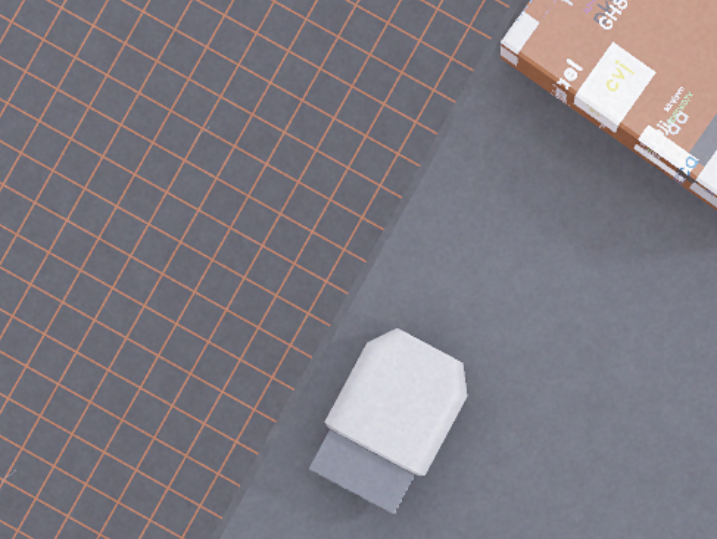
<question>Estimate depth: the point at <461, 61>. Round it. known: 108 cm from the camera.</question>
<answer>The depth of the point at <461, 61> is 108 cm.</answer>
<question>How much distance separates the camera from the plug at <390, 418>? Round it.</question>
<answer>Seen from the camera, the plug at <390, 418> lies at a depth of 44 cm.</answer>
